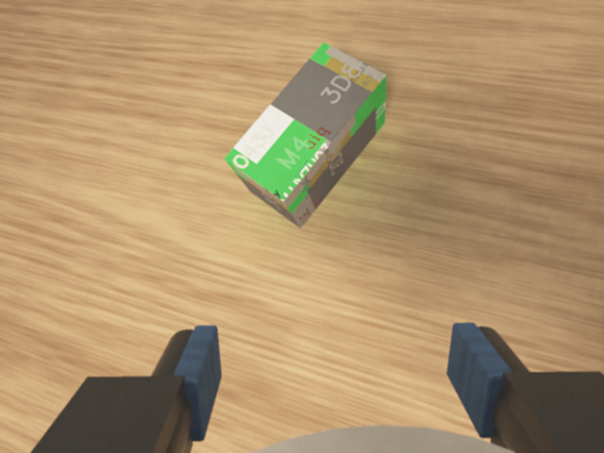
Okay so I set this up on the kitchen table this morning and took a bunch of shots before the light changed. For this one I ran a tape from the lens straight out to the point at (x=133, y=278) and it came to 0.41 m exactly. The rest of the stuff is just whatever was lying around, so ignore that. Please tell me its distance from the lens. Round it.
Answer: 0.41 m
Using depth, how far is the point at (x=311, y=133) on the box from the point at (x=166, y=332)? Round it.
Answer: Around 0.24 m
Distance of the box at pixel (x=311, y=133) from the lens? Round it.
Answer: Around 0.33 m
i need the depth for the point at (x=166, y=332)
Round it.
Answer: Around 0.39 m
